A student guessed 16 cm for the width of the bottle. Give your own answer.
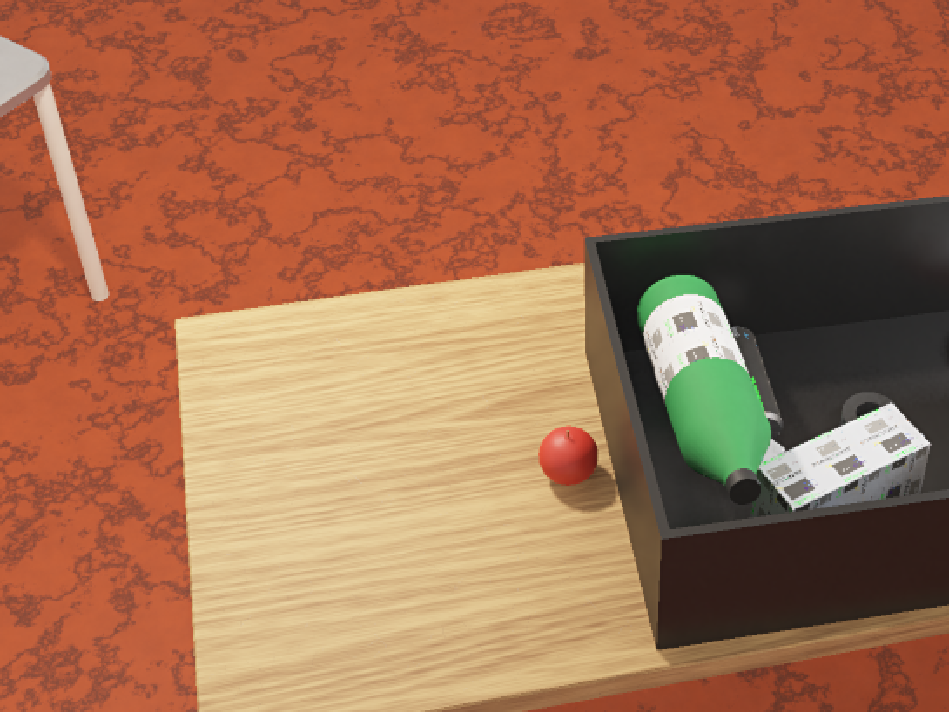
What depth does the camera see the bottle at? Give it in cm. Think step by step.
True size ≈ 8.6 cm
Edges: (665, 404), (749, 376)
Size in pixels = √((749 - 665)² + (404 - 376)²) = 89 px
Focal length ≈ 1750 px
Distance = focal length · true size / size in pixels = 1750 · 8.6 / 89 = 169.1 cm
